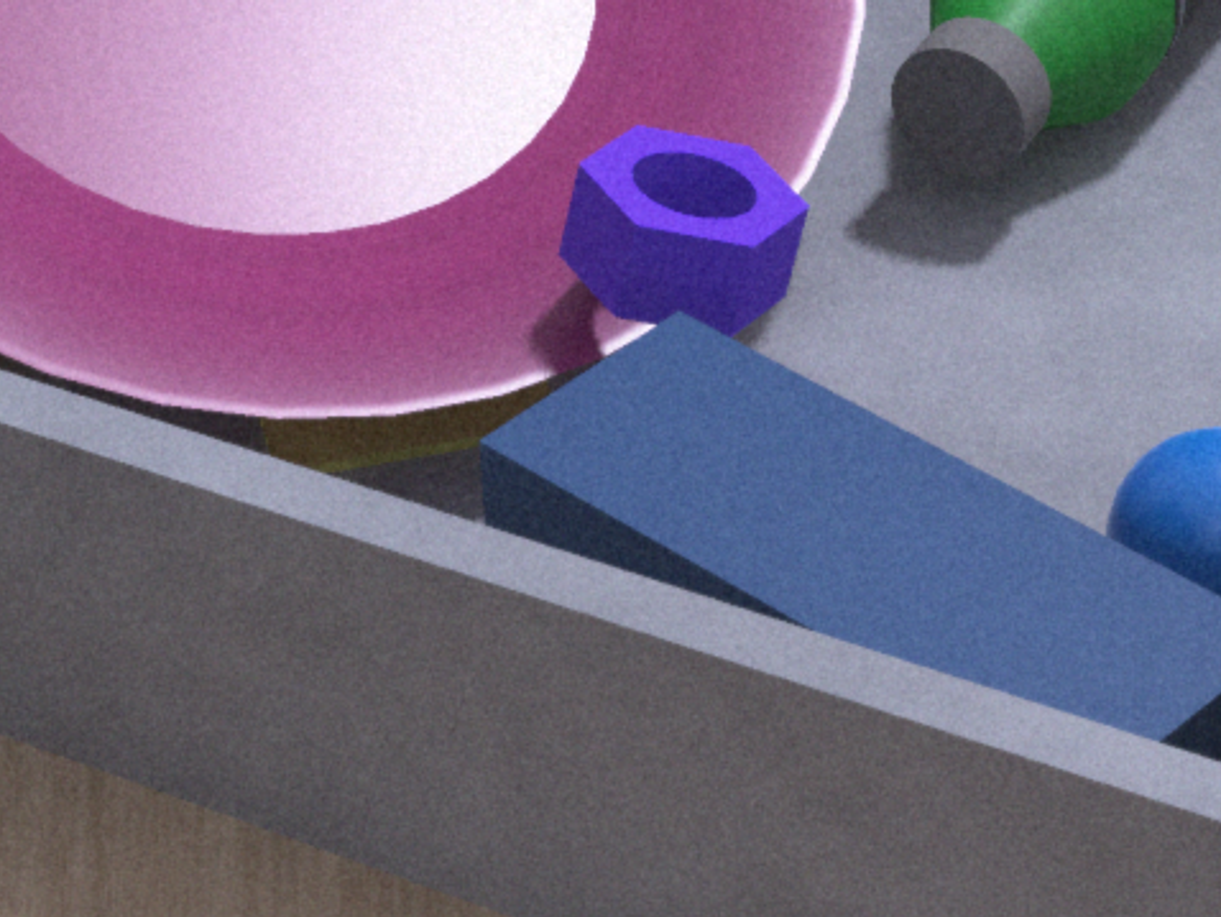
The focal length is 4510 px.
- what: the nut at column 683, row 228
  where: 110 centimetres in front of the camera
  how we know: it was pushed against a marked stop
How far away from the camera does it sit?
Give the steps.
Distance from the camera ≈ 110.0 cm, as given
There's nothing to calculate: the depth is 110.0 cm.
